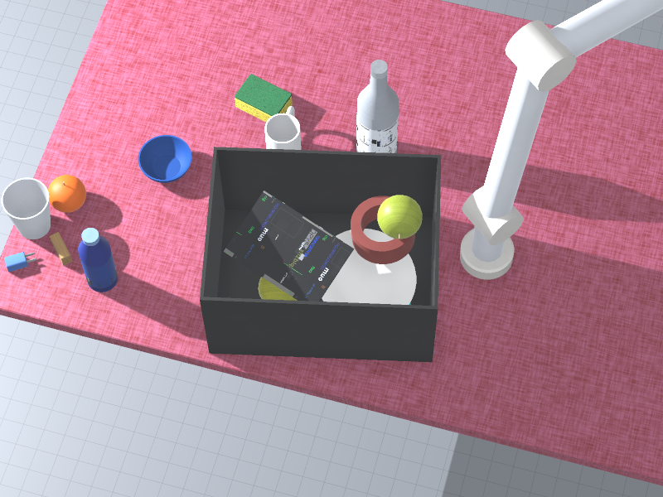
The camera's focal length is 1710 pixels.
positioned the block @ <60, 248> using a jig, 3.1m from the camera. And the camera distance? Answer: Depth: 3.1m.
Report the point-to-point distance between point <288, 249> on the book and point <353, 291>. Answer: It comes to 0.15m.
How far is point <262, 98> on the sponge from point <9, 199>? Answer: It comes to 0.51m.
